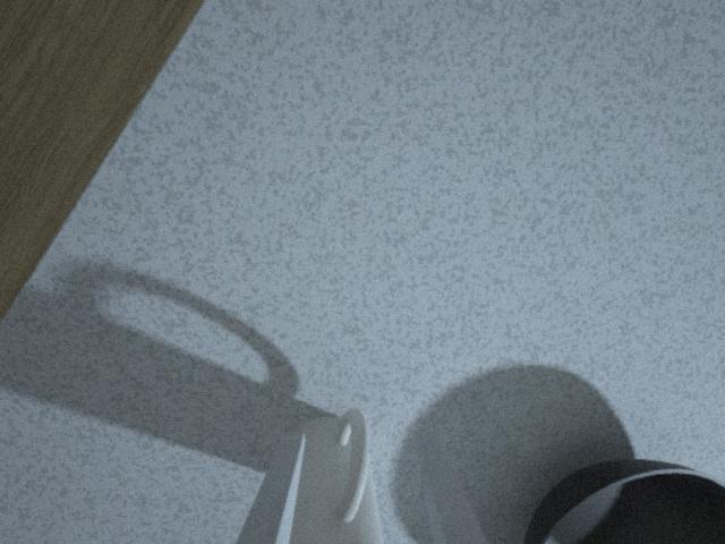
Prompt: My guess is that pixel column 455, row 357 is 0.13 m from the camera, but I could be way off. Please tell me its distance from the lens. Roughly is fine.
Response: Roughly 0.25 m from the viewpoint.

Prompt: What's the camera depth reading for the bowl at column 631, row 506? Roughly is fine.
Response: Its depth is about 0.29 m.

